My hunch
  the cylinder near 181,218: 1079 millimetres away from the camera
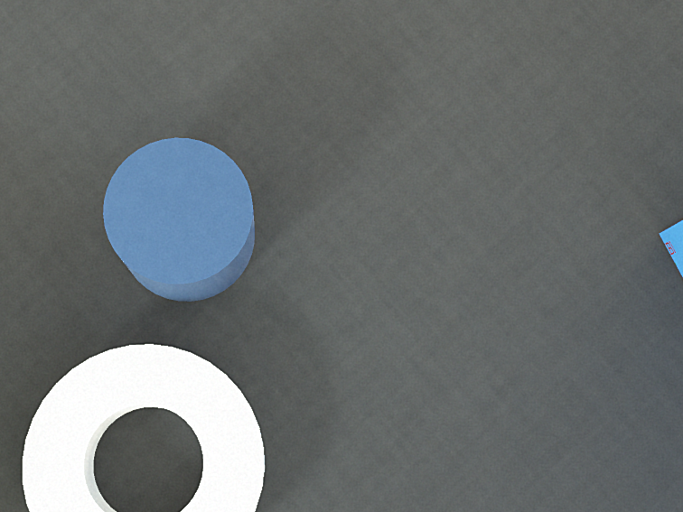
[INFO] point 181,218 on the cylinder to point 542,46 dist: 128 millimetres
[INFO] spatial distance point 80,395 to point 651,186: 177 millimetres
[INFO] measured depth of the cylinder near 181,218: 339 millimetres
